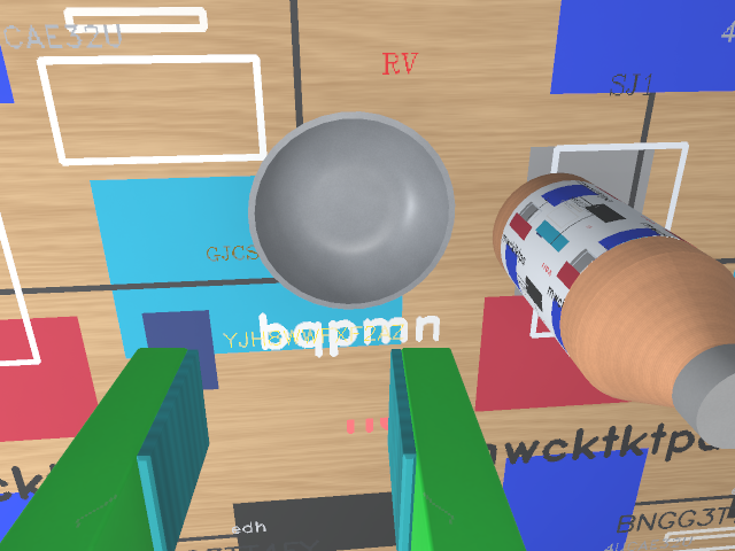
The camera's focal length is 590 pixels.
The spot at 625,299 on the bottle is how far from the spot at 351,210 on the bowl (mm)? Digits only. 141
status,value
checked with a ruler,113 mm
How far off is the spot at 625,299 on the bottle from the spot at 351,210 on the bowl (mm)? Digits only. 113
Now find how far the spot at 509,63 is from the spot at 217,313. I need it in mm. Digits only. 156
